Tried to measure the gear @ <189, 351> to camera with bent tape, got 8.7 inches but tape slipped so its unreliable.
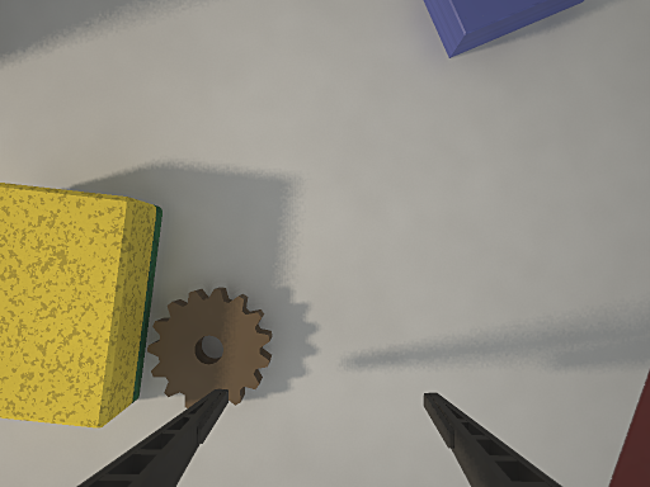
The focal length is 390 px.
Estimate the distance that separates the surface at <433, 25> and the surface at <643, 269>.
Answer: 6.1 inches
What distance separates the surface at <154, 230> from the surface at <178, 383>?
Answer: 2.7 inches
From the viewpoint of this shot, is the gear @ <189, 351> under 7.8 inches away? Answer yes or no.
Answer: yes
